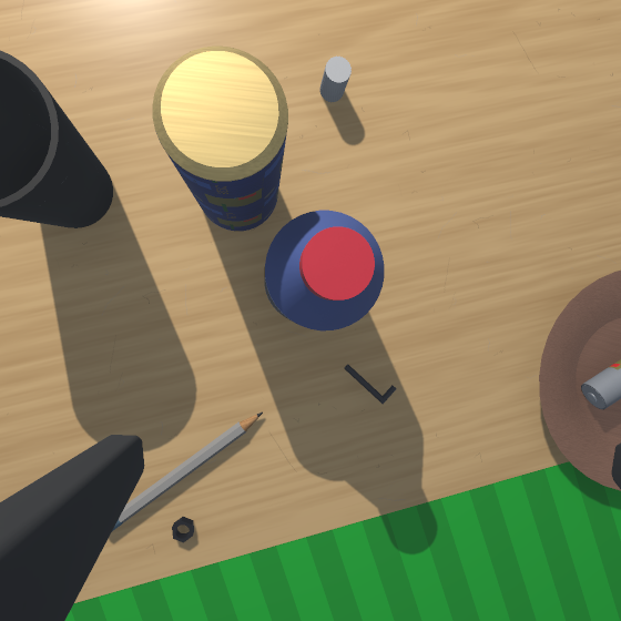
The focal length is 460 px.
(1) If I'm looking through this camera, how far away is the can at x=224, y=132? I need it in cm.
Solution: about 18 cm
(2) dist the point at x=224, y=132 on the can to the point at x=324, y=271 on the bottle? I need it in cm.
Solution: about 6.6 cm
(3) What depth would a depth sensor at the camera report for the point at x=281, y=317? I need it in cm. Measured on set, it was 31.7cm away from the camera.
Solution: 31.7 cm
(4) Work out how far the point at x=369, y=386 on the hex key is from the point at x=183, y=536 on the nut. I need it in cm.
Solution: about 15.9 cm
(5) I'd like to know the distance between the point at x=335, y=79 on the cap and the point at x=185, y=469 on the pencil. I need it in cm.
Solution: about 26.7 cm
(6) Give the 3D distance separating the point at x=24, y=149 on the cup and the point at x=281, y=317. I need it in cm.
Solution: about 18.3 cm
